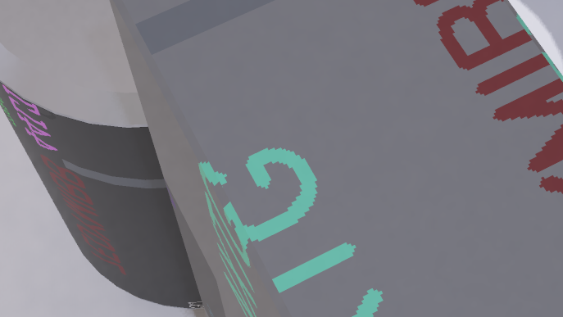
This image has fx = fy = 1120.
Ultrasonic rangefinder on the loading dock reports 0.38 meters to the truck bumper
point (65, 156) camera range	0.21 meters
